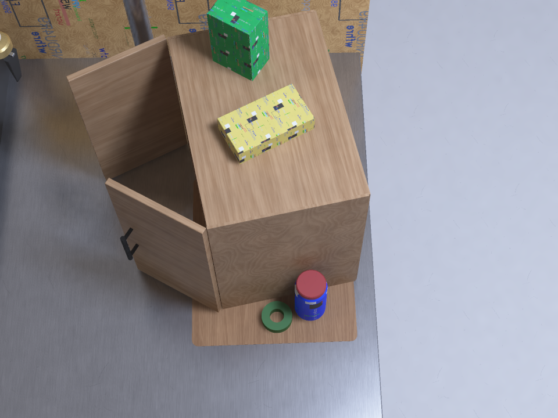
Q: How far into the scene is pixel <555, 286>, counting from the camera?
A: approximately 3.11 m
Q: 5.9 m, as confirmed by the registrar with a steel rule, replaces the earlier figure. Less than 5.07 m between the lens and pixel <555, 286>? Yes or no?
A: no
